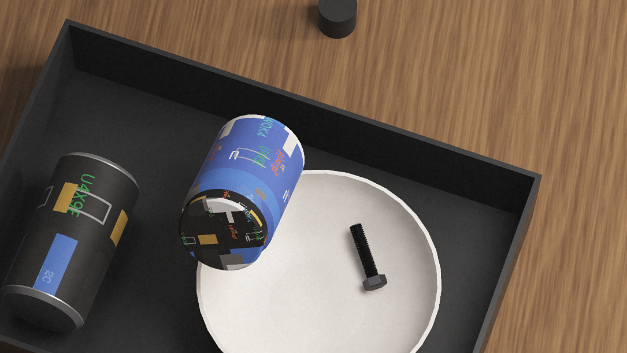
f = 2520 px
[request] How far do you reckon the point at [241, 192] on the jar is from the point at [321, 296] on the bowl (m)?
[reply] 0.16 m
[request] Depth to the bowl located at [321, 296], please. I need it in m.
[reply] 1.9 m
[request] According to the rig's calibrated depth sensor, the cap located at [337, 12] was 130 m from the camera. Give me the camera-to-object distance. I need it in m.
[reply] It looks closer to 1.98 m, so I'd double-check that 130 m.
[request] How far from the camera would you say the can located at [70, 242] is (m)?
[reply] 1.85 m
